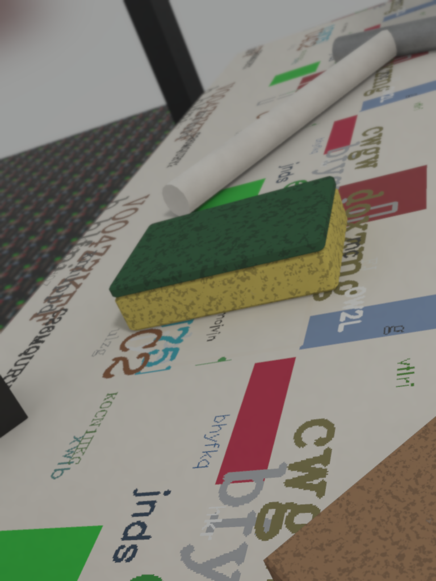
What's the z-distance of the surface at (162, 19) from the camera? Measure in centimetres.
Close to 133.1cm.

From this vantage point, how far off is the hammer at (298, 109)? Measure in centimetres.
Around 52.1cm.

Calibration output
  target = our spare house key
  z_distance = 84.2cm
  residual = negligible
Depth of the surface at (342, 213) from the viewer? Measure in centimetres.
35.7cm.

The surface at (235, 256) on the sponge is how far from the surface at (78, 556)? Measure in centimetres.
Around 14.7cm.

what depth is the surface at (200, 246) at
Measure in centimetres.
Roughly 34.4cm from the viewpoint.

